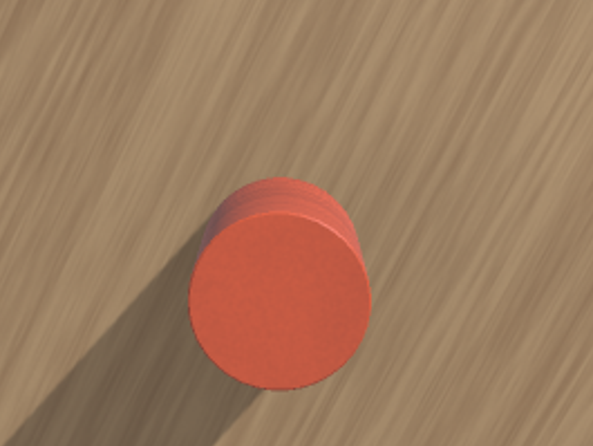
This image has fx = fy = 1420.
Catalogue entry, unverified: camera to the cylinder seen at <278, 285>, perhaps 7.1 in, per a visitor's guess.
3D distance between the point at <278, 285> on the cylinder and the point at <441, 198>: 1.7 in
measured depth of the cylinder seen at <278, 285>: 8 in
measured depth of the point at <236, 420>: 9.5 in
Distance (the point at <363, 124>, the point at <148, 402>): 2.3 in
